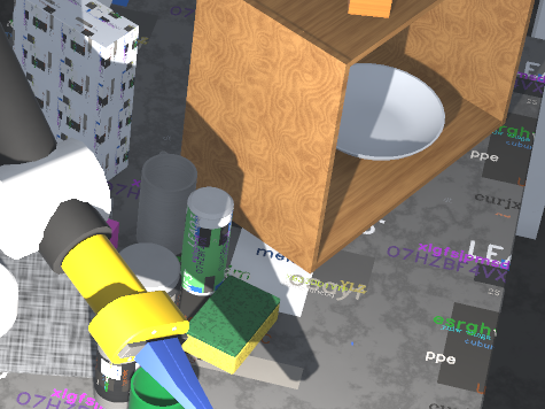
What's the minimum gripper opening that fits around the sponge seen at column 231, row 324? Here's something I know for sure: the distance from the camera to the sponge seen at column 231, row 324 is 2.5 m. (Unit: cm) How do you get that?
Distance from the camera: about 250.0 cm (your figure)
Opposite edges: (205, 303), (256, 344)
Size in pixels = sqrt((256 - 205)^2 + (344 - 303)^2) = 65 px
Focal length: about 2230 px
Actual size = distance from the camera * size in pixels / focal length = 250.0 * 65 / 2230 = 7.3 cm
